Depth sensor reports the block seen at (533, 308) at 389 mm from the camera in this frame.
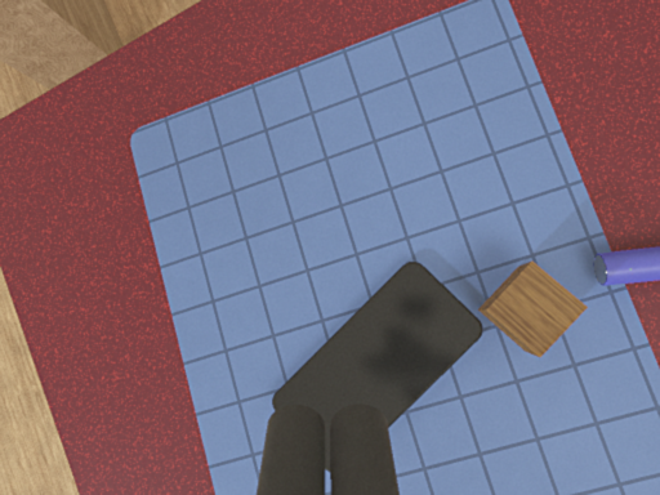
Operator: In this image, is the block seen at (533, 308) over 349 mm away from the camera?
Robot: Yep.
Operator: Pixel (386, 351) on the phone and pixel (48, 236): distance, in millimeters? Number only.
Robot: 393
